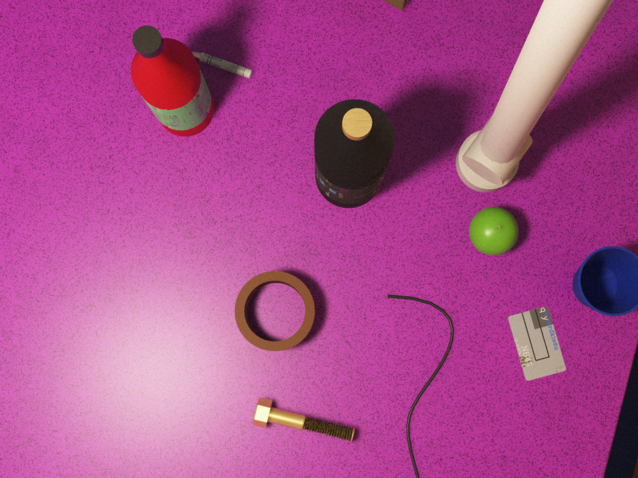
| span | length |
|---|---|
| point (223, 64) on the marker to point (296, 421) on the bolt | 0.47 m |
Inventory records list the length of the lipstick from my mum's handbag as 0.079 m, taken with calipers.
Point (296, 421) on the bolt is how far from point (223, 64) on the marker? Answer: 0.47 m
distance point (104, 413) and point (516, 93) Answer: 0.674 m
